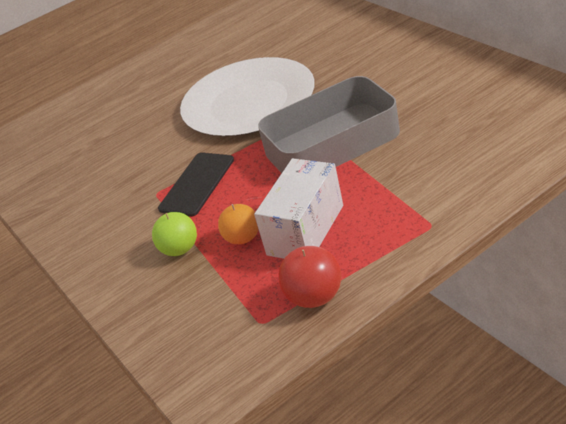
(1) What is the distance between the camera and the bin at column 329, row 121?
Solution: Maybe 1.385 m.
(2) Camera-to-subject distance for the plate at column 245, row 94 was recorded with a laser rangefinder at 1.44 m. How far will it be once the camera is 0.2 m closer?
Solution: That comes to 1.24 m.
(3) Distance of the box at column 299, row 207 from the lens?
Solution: 1.058 m.
